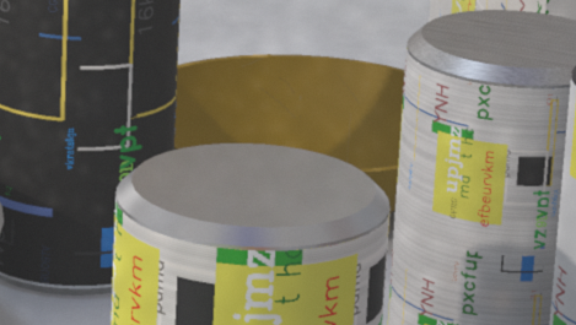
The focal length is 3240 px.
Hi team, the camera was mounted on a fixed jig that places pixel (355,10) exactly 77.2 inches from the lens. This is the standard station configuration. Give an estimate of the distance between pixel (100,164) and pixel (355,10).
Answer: 19.9 inches.
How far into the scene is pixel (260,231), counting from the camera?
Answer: 46 inches.
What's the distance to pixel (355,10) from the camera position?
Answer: 77.2 inches.
